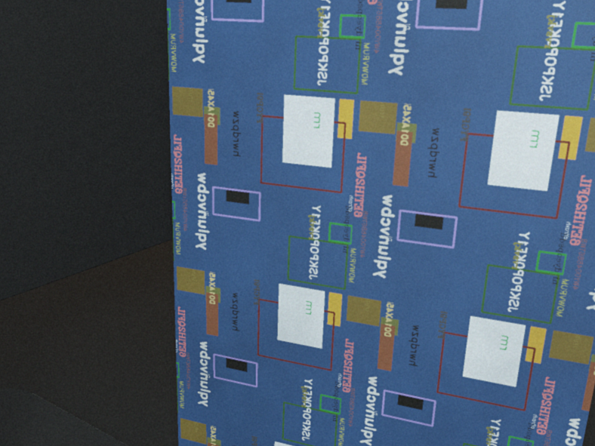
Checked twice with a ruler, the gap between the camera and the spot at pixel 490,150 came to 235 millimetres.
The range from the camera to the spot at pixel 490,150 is 235 millimetres.
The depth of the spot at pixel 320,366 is 285 millimetres.
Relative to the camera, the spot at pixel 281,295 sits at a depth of 281 millimetres.
